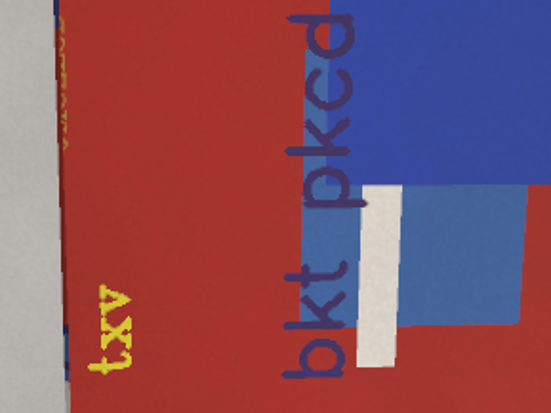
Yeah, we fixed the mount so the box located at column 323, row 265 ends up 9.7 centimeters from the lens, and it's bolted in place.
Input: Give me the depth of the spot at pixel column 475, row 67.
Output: About 9.5 centimeters
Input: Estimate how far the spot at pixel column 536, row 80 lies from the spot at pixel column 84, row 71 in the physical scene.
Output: About 4.5 centimeters
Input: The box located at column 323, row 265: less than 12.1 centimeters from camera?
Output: Yes
